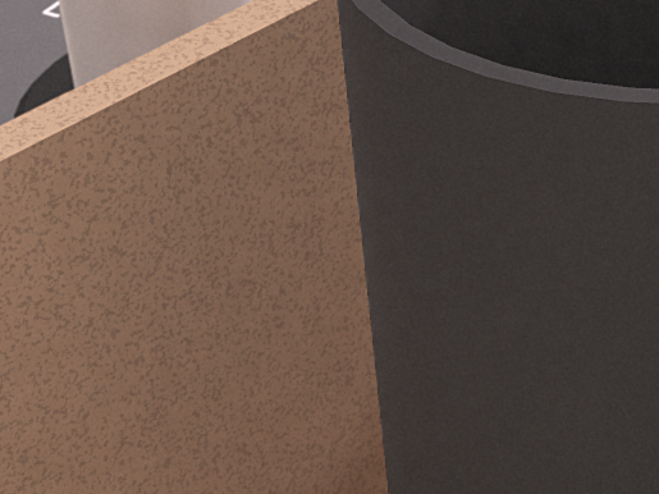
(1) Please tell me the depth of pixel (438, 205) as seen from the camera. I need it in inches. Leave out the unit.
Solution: 9.1
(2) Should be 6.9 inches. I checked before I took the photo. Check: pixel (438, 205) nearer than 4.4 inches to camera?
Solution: No.
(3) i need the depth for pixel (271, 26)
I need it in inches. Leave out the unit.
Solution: 9.7
